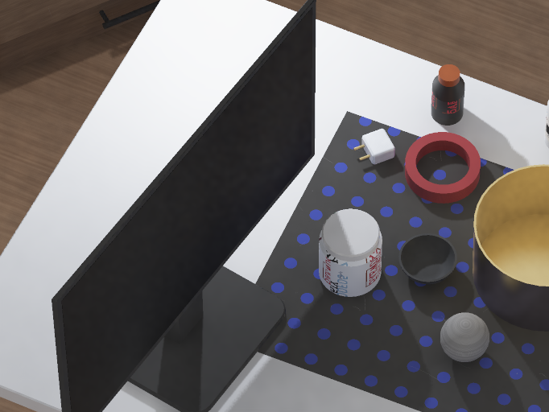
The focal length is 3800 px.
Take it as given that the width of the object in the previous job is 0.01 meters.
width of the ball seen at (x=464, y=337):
0.06 meters
